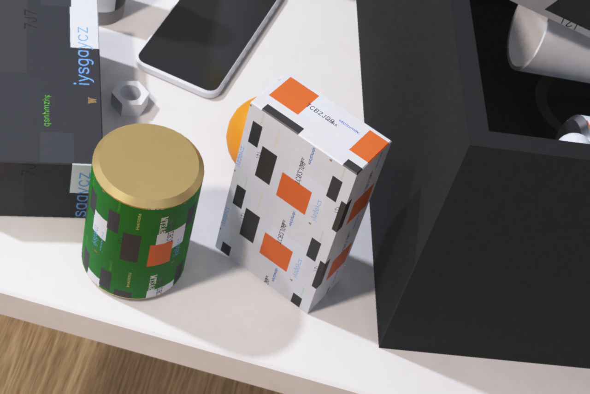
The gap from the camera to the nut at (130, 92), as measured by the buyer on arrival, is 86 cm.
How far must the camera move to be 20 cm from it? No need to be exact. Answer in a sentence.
It works out to 66 cm.
